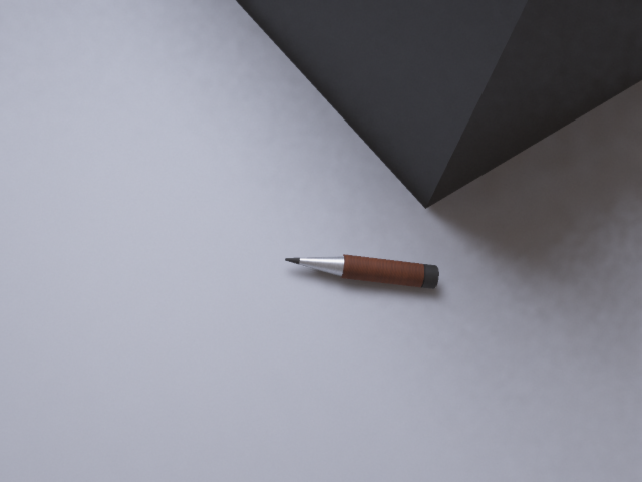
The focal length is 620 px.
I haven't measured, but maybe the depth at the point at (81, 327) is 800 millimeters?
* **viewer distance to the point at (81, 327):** 383 millimeters
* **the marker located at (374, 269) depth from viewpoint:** 413 millimeters
